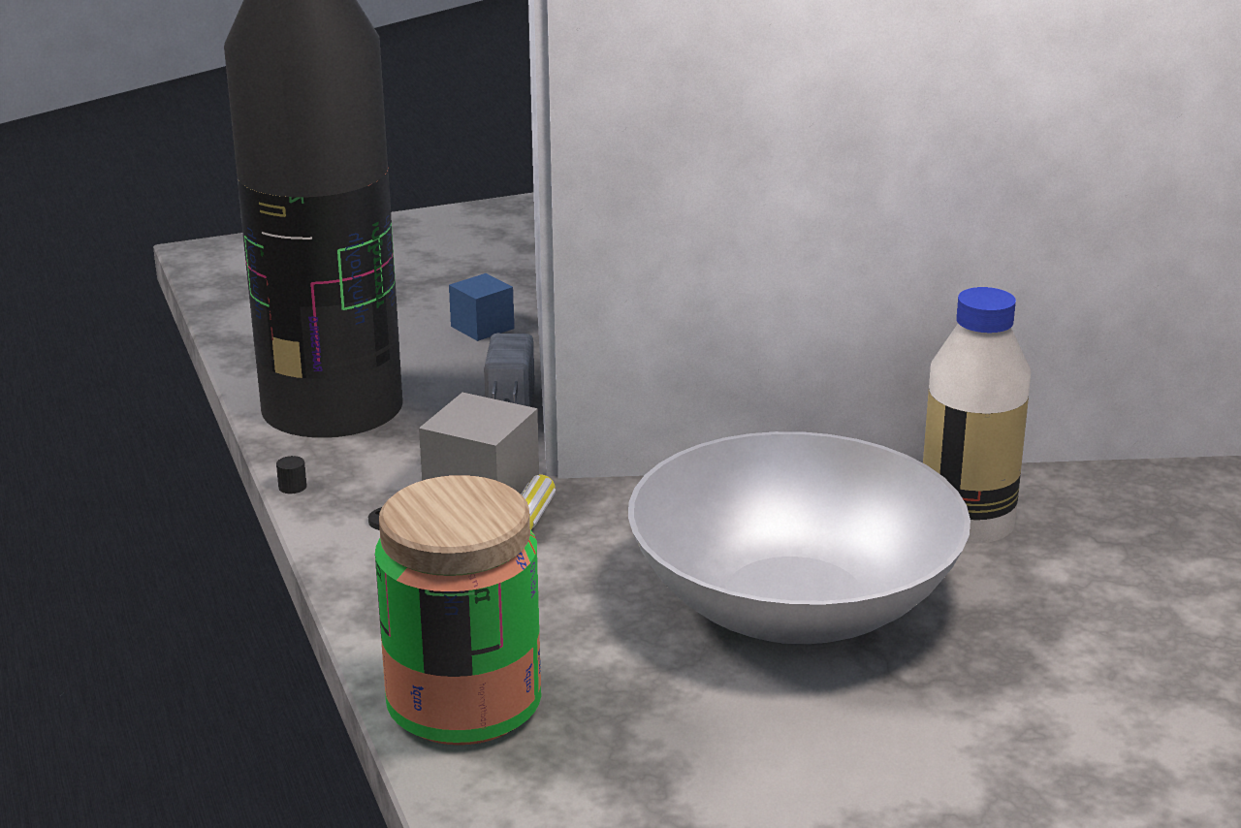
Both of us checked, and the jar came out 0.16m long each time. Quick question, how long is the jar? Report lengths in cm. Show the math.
Physical size = 16.0 cm (as stated)
No estimate is needed, so the answer is 16.0 cm.
